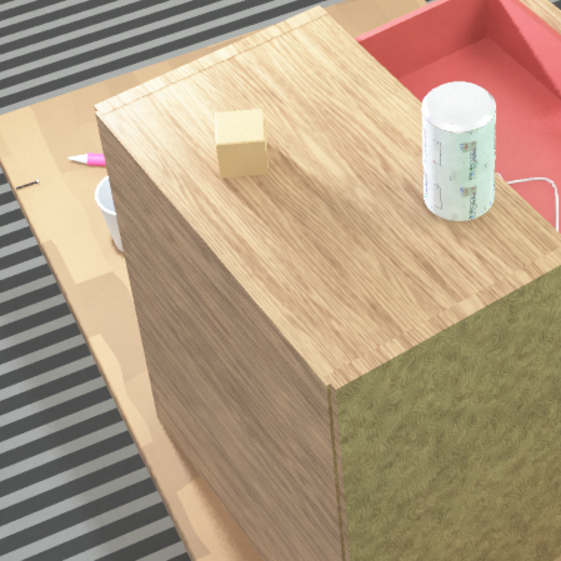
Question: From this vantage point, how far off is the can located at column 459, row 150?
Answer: Around 152 cm

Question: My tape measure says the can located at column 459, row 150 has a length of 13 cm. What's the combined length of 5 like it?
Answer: 65 cm

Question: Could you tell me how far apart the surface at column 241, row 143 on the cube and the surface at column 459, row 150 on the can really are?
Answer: Around 22 cm

